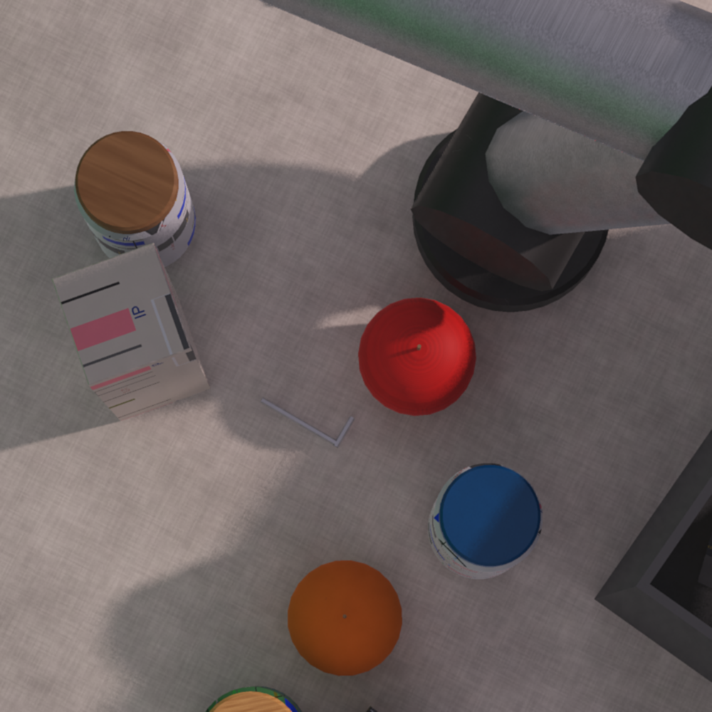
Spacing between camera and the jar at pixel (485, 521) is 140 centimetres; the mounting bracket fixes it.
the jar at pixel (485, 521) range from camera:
140 centimetres
